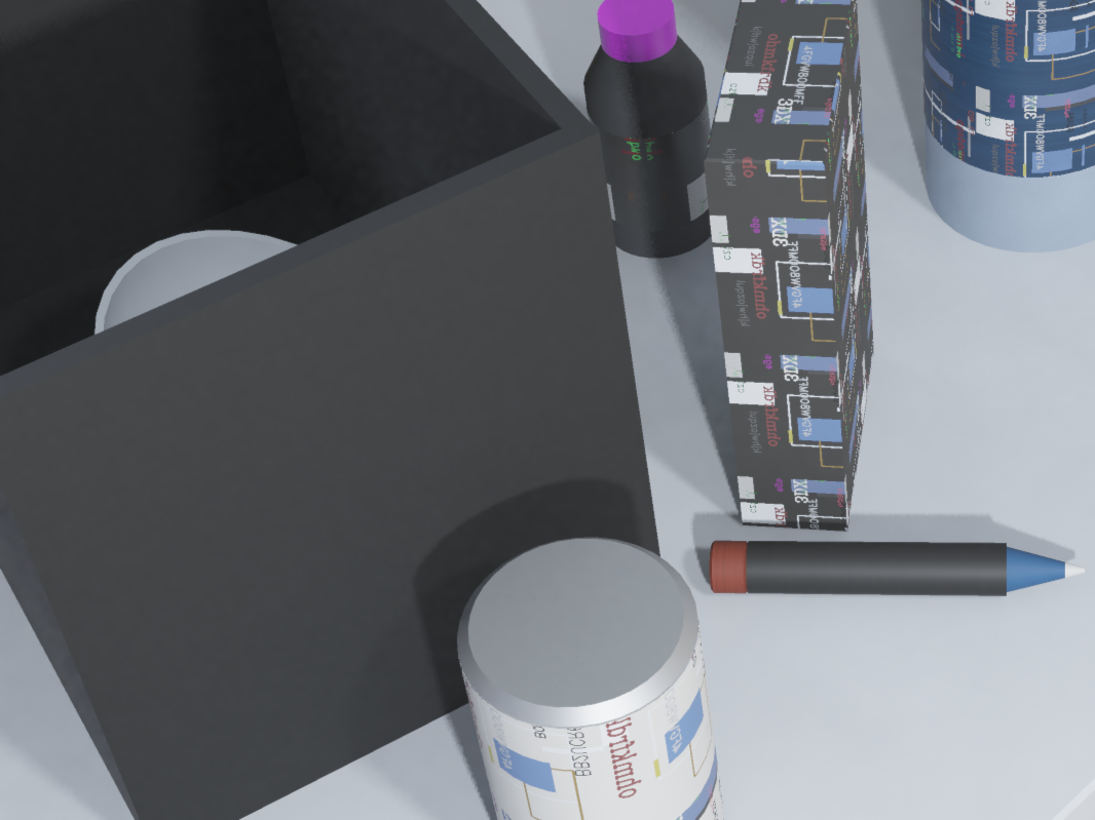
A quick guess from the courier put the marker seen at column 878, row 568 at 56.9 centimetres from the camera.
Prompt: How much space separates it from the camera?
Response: 90.5 centimetres from the camera.

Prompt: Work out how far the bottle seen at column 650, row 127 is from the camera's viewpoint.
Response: Around 100.3 centimetres.

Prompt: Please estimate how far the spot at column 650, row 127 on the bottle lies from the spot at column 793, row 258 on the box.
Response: 17.6 centimetres or so.

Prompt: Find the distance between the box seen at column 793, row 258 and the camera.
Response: Close to 84.4 centimetres.

